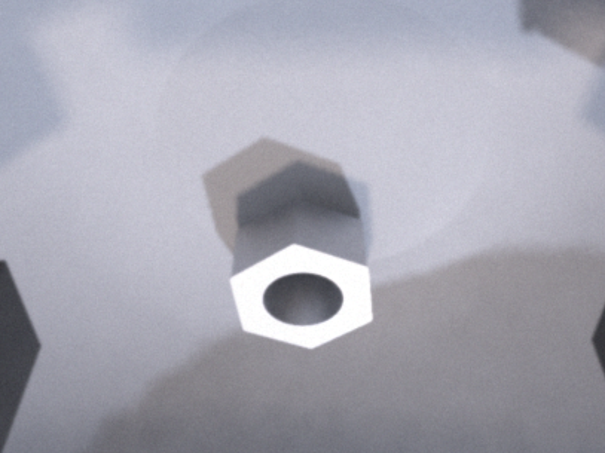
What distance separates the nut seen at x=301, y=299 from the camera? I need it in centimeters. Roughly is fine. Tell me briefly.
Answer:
The depth is 18 cm.
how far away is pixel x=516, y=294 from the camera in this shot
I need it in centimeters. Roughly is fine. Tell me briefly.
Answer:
That's 18 cm.
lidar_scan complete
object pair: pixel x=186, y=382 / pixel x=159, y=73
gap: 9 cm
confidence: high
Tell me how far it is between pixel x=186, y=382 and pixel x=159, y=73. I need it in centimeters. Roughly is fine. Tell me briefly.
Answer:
I get 9 cm.
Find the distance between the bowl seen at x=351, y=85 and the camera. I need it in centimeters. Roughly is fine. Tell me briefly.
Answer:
The depth is 16 cm.
